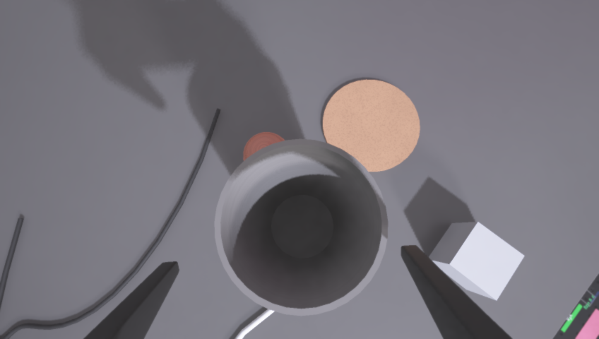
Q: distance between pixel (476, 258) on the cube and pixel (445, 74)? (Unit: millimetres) About 172 millimetres.
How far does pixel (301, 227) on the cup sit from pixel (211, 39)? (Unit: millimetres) About 207 millimetres.
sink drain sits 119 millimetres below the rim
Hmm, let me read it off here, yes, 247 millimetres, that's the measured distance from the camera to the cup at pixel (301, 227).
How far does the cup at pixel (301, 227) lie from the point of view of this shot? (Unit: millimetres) 247 millimetres.
